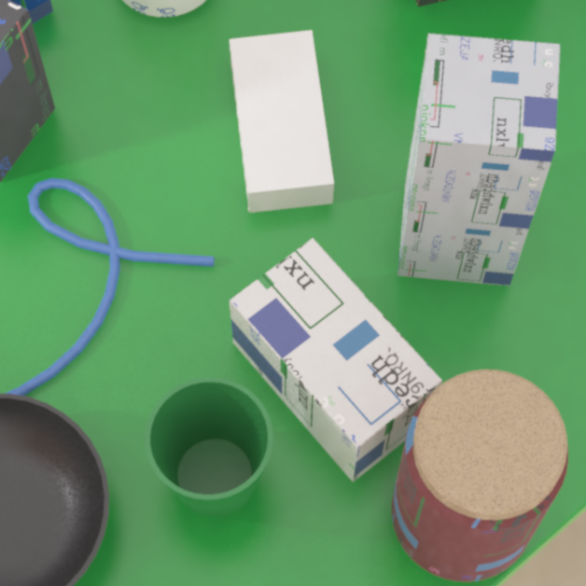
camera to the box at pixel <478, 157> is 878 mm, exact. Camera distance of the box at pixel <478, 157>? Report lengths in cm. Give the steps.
Depth = 87.8 cm (from the question)
There's nothing to calculate: the depth is 87.8 cm.
